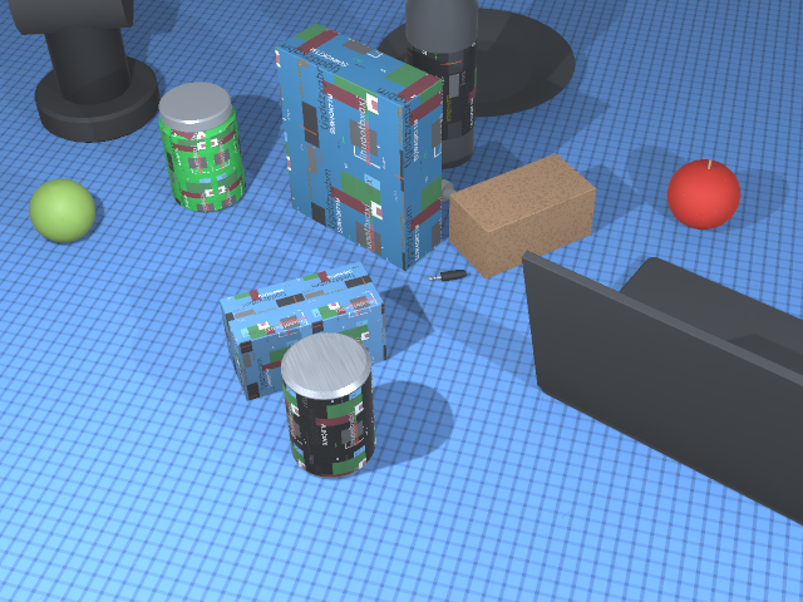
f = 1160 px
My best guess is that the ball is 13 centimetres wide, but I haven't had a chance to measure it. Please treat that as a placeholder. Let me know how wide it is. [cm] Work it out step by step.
Depth ≈ 119.1 cm
Edge pixels: (39, 232), (85, 187)
Size in the image = sqrt((85 - 39)^2 + (232 - 187)^2) = 64 px
Real size = depth * size in the image / focal length = 119.1 * 64 / 1160 = 6.6 cm
